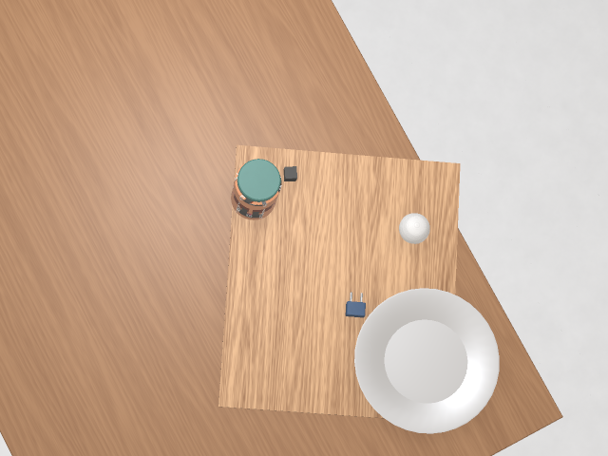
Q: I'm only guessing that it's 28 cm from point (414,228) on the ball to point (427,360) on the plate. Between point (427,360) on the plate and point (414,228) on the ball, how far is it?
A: 24 cm
